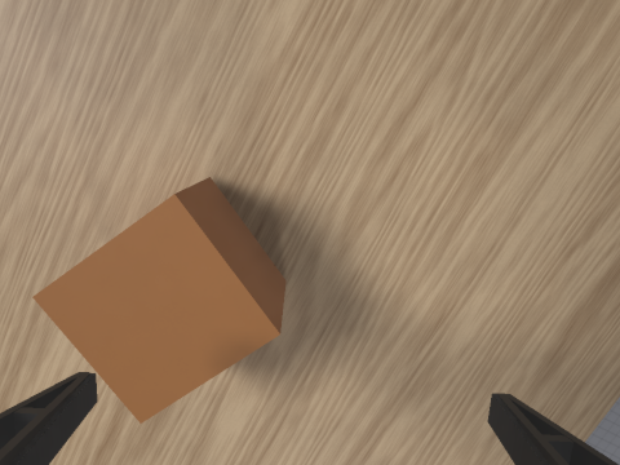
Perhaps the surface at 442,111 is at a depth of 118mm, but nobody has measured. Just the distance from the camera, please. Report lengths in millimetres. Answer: Around 158mm.
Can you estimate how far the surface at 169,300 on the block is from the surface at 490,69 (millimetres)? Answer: Around 129mm.
